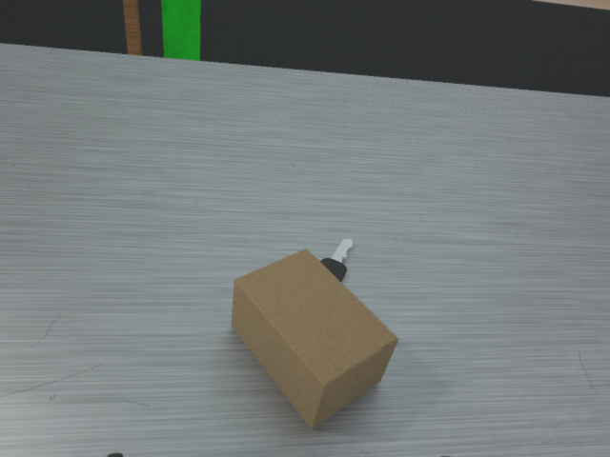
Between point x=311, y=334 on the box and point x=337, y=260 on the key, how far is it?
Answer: 3.9 inches
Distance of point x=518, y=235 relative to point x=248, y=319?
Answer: 9.1 inches
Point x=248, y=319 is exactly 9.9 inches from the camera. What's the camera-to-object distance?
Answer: 9.9 inches
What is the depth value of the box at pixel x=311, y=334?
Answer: 9 inches
